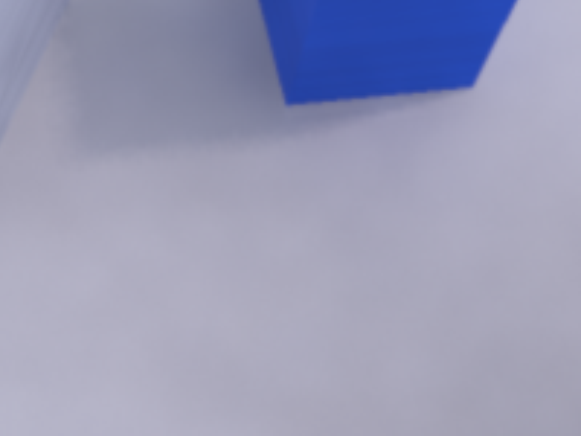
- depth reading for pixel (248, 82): 0.276 m
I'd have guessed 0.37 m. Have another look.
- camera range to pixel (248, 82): 0.276 m
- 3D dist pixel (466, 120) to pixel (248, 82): 0.046 m
